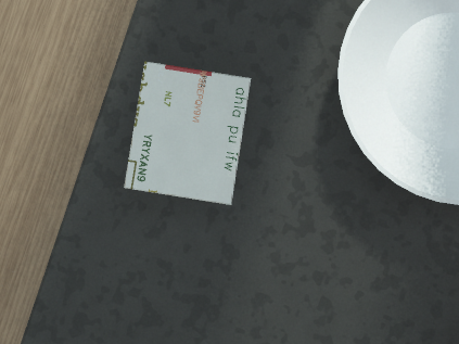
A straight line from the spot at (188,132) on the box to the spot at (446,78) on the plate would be 17.4 cm long.
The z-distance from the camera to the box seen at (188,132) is 53.4 cm.
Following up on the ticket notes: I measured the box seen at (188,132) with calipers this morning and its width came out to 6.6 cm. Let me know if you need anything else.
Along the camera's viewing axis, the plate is 56.4 cm out.
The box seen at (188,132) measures 6.6 cm across.
